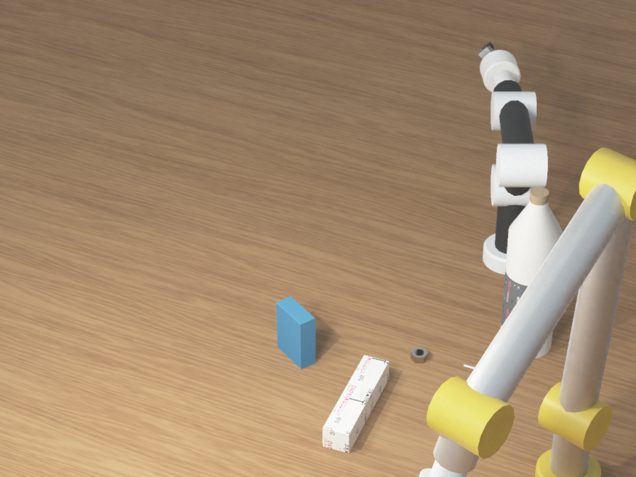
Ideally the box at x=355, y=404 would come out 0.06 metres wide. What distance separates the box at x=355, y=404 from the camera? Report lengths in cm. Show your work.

True size ≈ 5.4 cm
Edge pixels: (341, 395), (370, 411)
Size in the image = sqrt((370 - 341)^2 + (411 - 395)^2) = 33 px
Focal length ≈ 1580 px
Depth = focal length * true size / size in the image = 1580 * 5.4 / 33 = 258.5 cm
